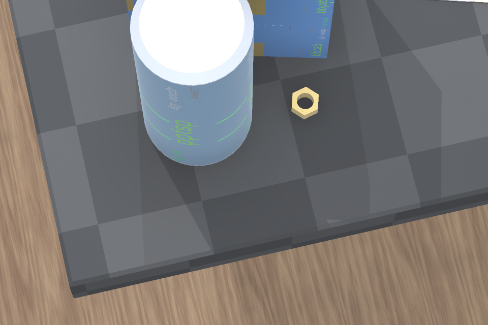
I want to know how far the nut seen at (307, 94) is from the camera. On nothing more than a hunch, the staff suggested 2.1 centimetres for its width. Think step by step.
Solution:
Physical size ≈ 1.3 cm
Edge pixels: (292, 102), (317, 103)
Size in pixels = √((317 − 292)² + (103 − 102)²) = 25 px
Focal length ≈ 1940 px
Distance from the camera = focal length × physical size ÷ size in pixels = 1940 × 1.3 ÷ 25 = 100.9 cm
